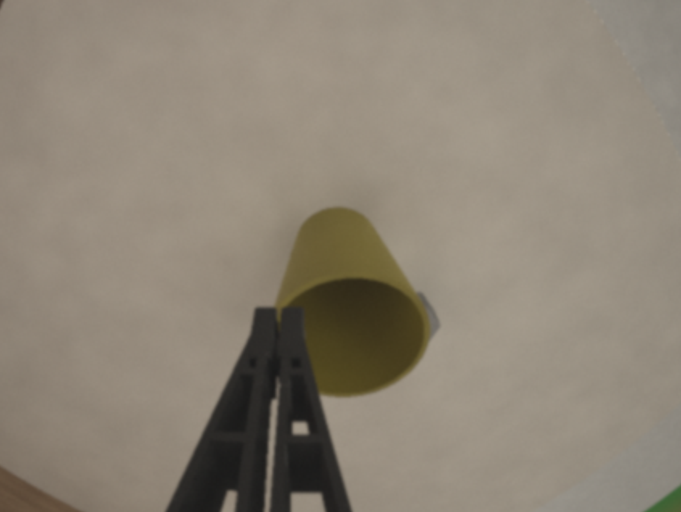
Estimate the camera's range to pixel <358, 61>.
23.6 cm
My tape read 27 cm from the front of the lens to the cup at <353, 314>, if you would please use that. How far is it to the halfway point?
13.5 cm
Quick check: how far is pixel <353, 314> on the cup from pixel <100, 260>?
19 cm
